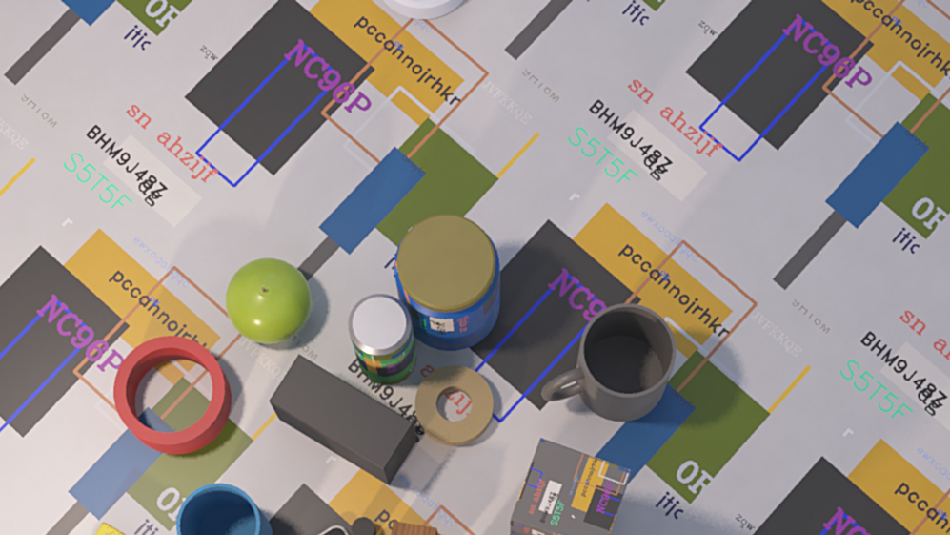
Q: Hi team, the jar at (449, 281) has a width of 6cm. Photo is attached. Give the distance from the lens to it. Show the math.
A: Real size = 6.0 cm (from the question)
Edges: (395, 282), (499, 282)
Size in the image = 499 - 395 = 104 px
Focal length ≈ 2080 px
Distance from the camera = focal length · real size / size in the image = 2080 · 6.0 / 104 = 120.0 cm
